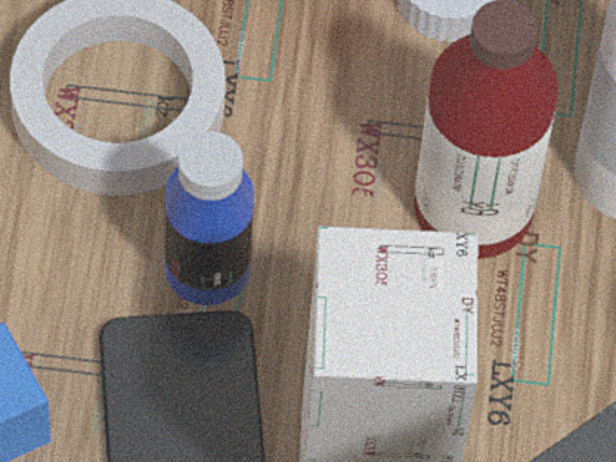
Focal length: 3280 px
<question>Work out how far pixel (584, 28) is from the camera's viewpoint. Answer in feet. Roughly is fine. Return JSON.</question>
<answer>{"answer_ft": 6}</answer>
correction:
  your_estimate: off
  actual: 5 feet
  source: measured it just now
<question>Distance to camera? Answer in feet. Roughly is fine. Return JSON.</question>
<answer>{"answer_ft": 5}</answer>
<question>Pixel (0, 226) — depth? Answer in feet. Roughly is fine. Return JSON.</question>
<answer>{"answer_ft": 5}</answer>
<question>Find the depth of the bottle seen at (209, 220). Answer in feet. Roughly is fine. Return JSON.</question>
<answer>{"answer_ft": 5}</answer>
